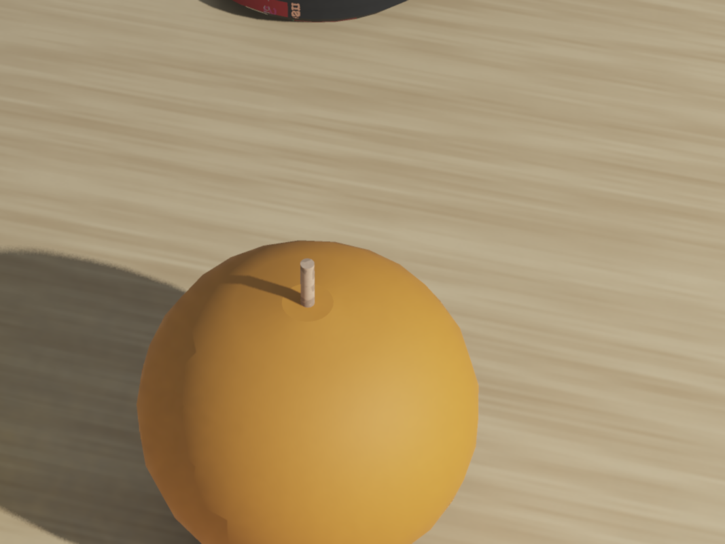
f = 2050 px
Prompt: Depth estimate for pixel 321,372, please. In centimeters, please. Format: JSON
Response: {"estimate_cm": 36.1}

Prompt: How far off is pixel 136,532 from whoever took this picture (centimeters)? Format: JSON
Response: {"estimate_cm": 40.8}

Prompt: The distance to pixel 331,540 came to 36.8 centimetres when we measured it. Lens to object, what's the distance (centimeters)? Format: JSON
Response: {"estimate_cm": 36.8}

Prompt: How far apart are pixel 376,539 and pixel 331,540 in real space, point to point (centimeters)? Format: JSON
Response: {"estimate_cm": 0.9}

